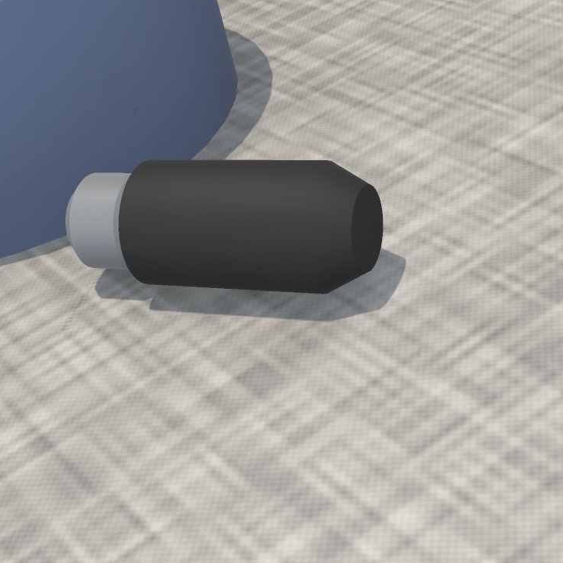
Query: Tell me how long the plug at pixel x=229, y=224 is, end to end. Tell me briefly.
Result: Probably 5.4 cm.
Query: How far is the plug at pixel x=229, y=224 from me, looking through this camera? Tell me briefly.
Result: 20.5 cm from the camera.
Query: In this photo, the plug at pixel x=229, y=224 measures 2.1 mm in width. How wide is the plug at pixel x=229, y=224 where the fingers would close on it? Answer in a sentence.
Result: 2.1 mm can't be right. It looks like about 2.1 cm.
